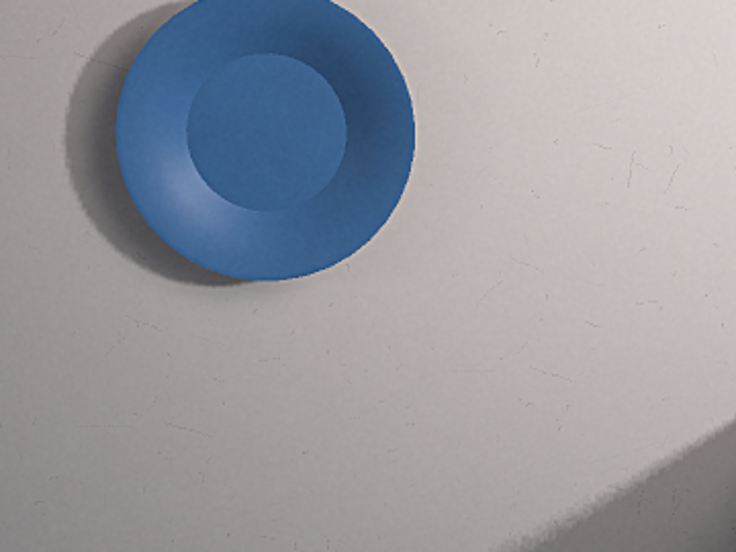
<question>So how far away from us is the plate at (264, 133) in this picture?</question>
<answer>about 378 millimeters</answer>
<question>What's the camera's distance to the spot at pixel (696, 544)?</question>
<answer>about 502 millimeters</answer>
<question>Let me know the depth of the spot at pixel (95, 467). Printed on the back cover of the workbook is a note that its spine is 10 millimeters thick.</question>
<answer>about 442 millimeters</answer>
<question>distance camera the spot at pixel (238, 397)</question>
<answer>about 435 millimeters</answer>
